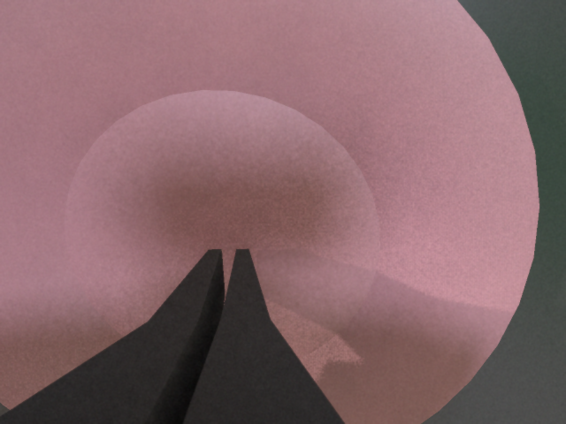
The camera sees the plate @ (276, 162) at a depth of 8.5 cm.
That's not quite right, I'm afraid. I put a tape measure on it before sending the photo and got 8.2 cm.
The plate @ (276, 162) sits 8.2 cm from the camera.
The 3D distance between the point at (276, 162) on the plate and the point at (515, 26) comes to 5.8 cm.
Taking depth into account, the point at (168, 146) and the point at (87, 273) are 4.1 cm apart.
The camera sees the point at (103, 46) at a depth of 6.7 cm.
